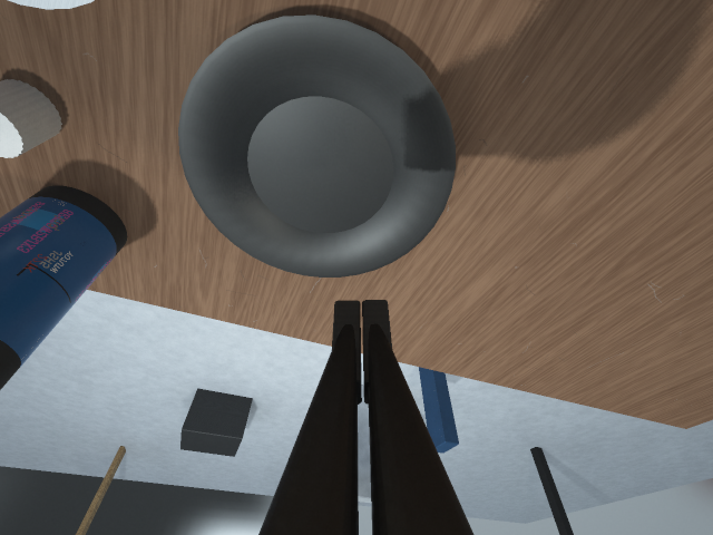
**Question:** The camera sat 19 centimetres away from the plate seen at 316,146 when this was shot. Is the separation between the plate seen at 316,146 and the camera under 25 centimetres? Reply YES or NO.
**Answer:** YES.

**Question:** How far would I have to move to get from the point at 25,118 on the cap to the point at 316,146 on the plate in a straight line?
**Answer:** About 15 centimetres.

